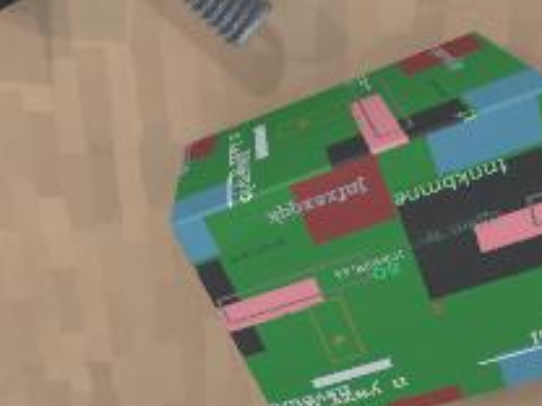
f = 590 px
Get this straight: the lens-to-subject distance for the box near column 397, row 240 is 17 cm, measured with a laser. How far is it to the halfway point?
8.5 cm
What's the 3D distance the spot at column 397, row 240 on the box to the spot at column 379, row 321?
2.8 cm
